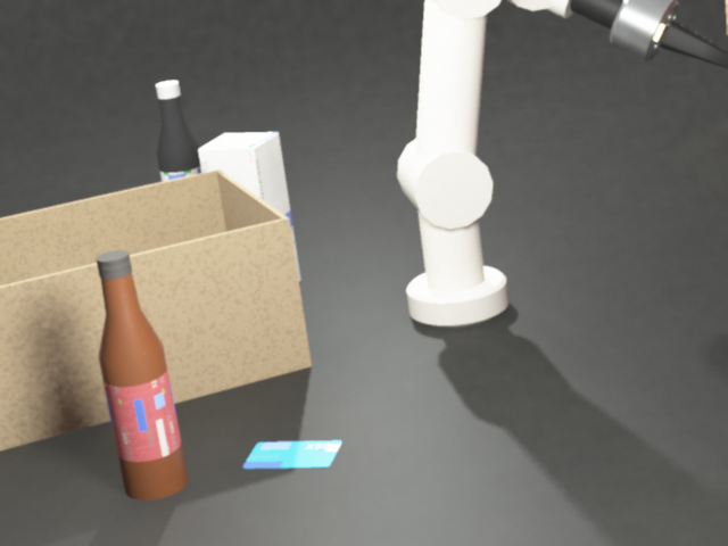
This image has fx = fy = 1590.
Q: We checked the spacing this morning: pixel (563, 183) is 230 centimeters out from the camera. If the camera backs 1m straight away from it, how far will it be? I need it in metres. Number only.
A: 3.3
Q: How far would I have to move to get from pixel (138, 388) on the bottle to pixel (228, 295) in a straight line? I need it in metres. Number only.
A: 0.26
